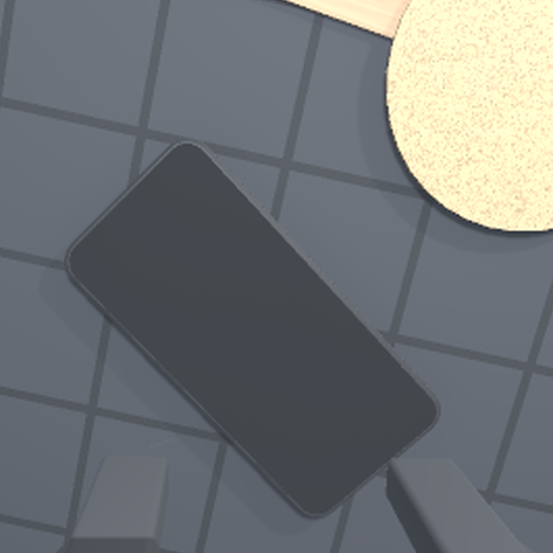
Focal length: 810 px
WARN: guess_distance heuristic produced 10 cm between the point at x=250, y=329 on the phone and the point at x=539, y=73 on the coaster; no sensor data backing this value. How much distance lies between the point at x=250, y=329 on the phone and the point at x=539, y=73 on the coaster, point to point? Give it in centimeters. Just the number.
13
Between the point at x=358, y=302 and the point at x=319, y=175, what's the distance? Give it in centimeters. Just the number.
5
